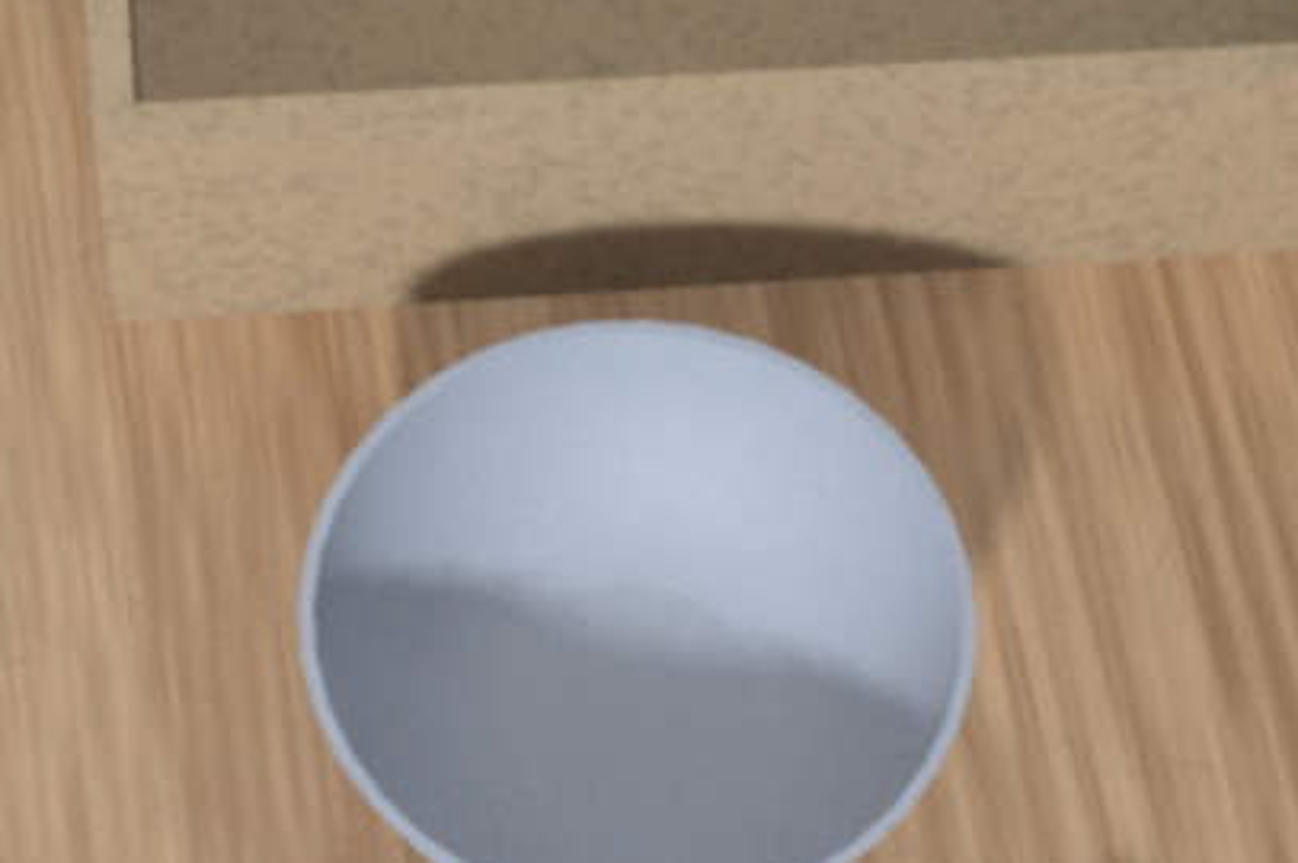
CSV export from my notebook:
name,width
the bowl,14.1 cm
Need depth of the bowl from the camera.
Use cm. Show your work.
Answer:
Real size ≈ 14.1 cm (your figure)
Endpoints: (409, 393), (865, 849)
Apparent size = √((865 - 409)² + (849 - 393)²) = 645 px
Focal length ≈ 3990 px
Depth = focal length × real size / apparent size = 3990 × 14.1 / 645 = 87.2 cm
